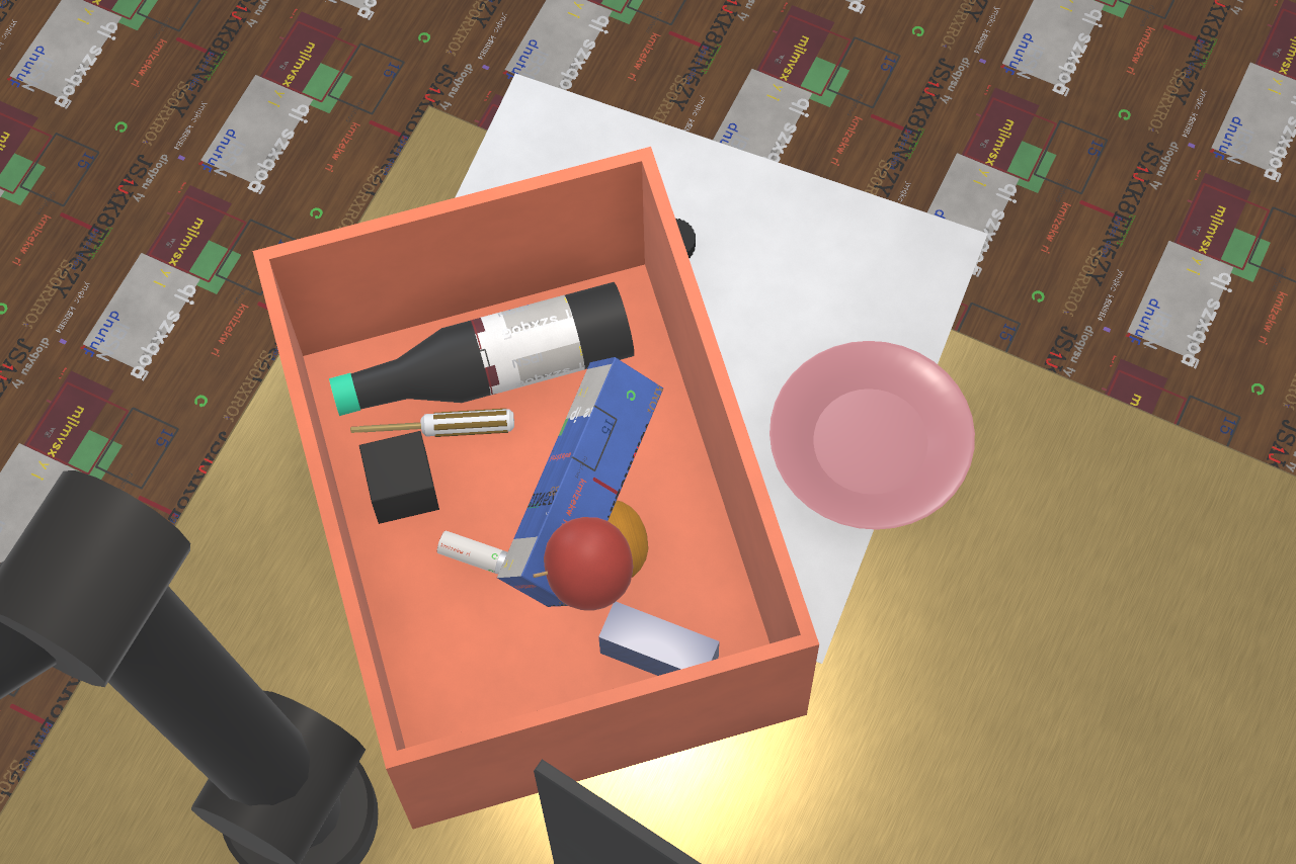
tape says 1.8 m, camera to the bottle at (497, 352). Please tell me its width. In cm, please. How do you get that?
Distance = 180.0 cm (your figure)
Opposite edges: (470, 320), (490, 395)
Apparent size = √((490 - 470)² + (395 - 320)²) = 78 px
Focal length ≈ 2360 px
Real size = distance × apparent size / focal length = 180.0 × 78 / 2360 = 5.9 cm
